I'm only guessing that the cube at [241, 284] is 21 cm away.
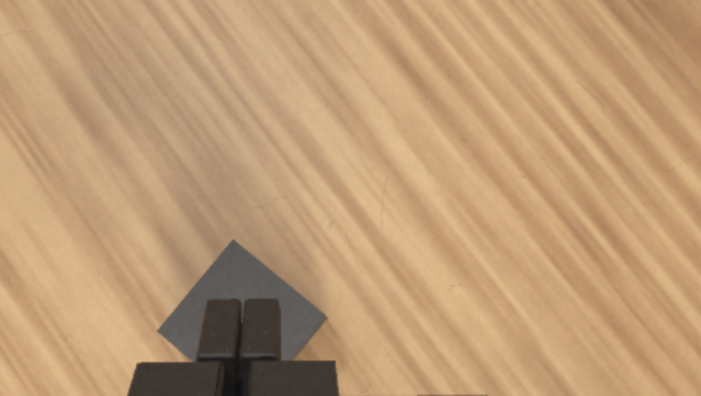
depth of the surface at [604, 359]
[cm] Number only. 24.6
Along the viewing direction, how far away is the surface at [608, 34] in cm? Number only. 26.7
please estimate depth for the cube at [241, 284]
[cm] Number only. 21.6
